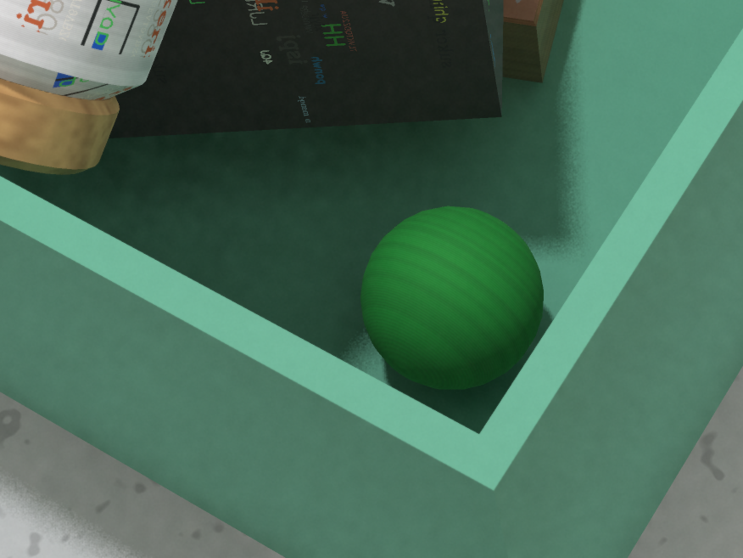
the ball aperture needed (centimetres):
3.9
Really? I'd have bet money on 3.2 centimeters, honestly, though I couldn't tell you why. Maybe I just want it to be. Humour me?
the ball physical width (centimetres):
3.9
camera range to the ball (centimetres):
43.8
